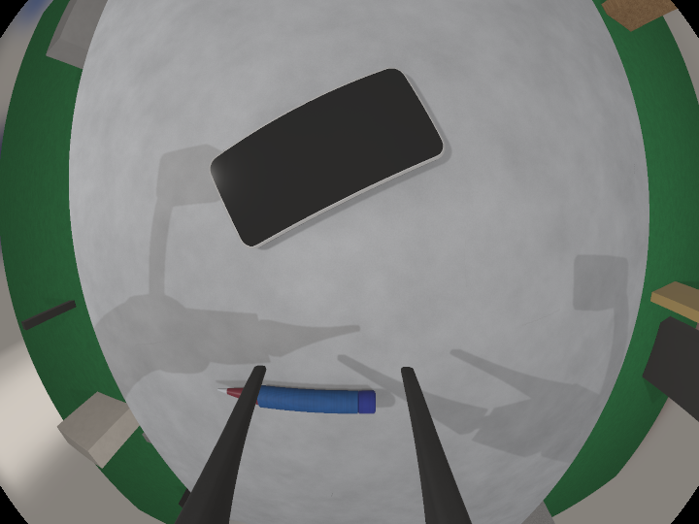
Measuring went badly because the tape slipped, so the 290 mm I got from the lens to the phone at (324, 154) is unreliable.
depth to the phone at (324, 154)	144 mm
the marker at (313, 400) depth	170 mm
